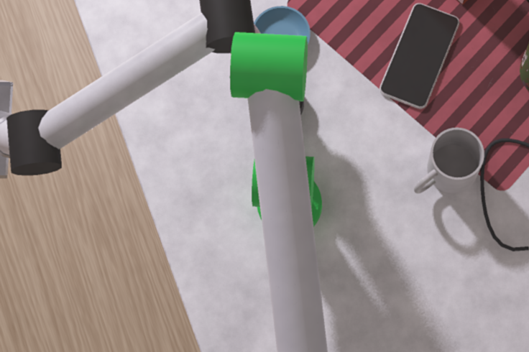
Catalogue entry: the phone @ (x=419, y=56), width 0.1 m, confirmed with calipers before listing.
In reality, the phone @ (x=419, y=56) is 0.1 m wide.
